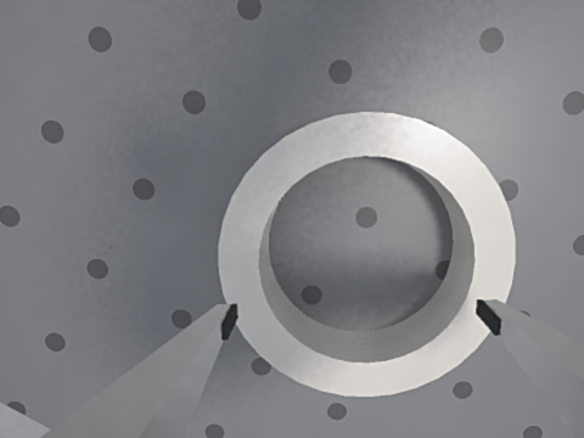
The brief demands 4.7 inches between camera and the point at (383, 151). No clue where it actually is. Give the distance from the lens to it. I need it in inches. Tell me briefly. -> The depth is 5 inches.
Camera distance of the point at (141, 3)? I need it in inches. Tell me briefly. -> The depth is 5.8 inches.
